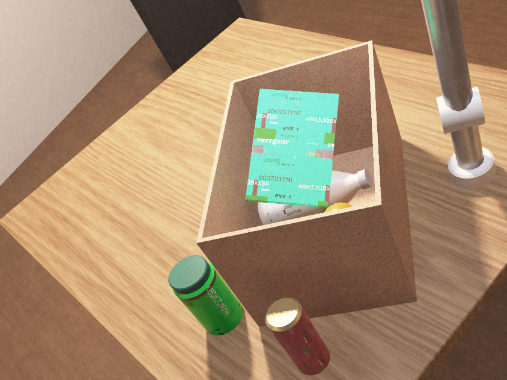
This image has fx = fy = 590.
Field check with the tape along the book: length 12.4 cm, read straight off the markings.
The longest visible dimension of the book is 12.4 cm.
